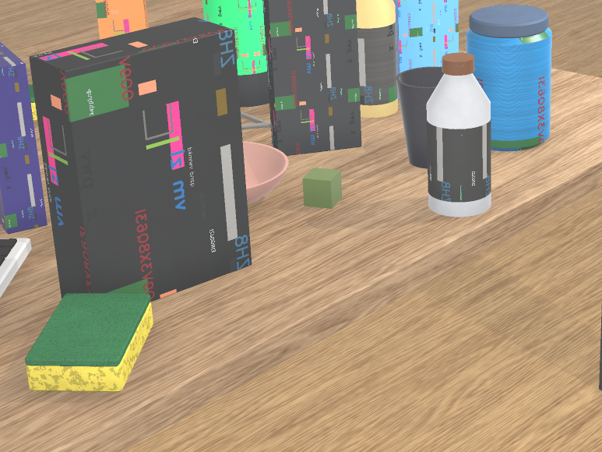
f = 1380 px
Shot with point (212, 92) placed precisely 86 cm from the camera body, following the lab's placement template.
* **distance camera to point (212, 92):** 86 cm
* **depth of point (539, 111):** 108 cm
